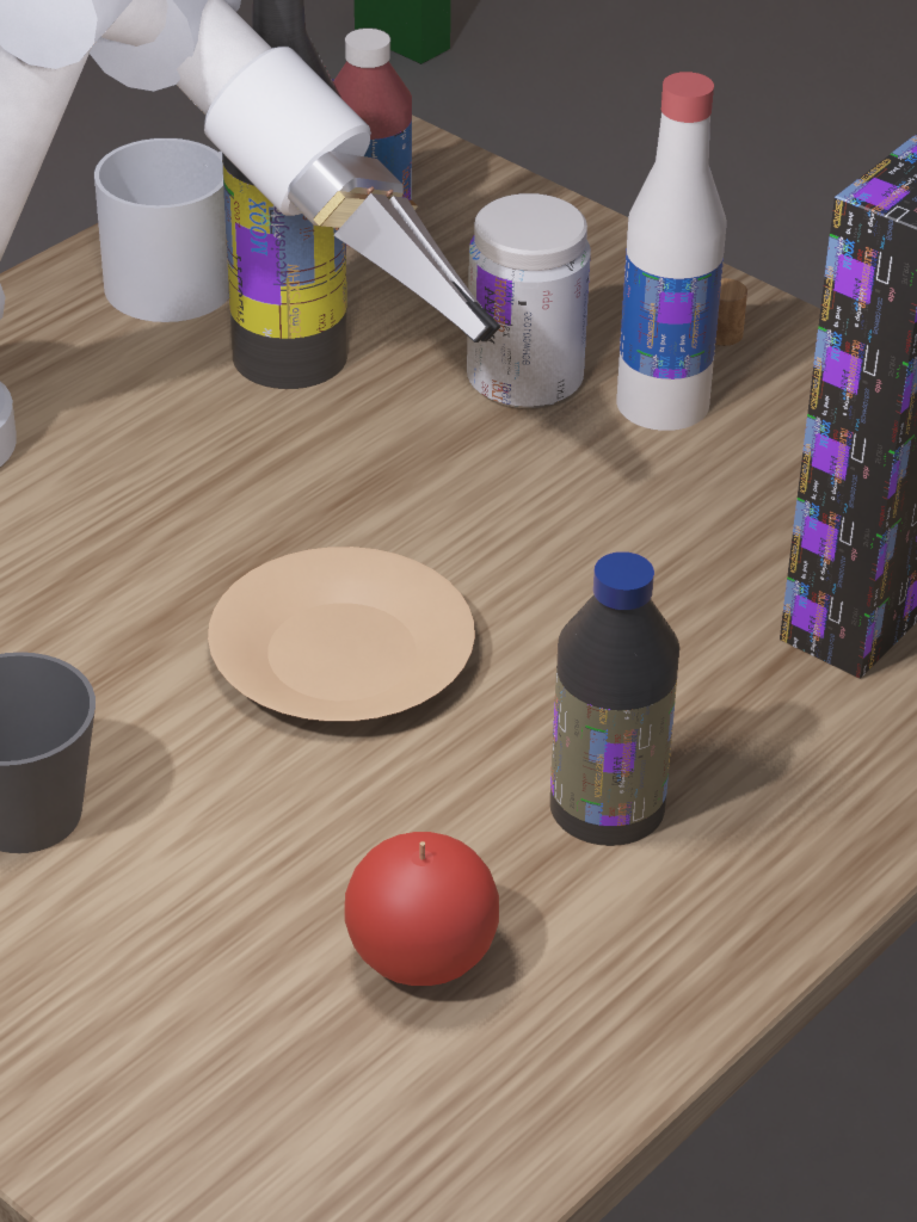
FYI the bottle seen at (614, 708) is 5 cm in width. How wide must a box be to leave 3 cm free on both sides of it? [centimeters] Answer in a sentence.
That comes to 11 cm.
